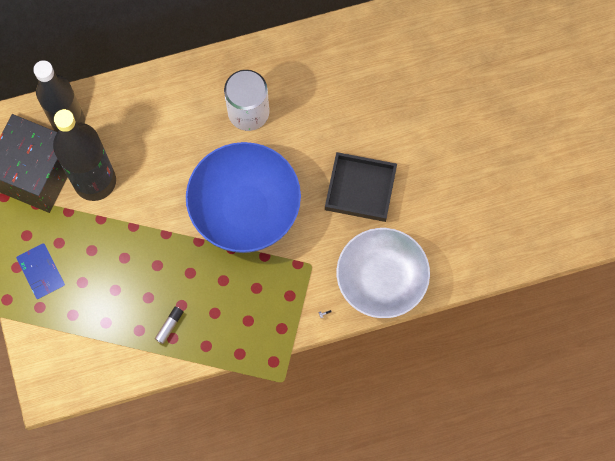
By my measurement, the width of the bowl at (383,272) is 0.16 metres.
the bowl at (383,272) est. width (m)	0.16
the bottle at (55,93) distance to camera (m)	2.27
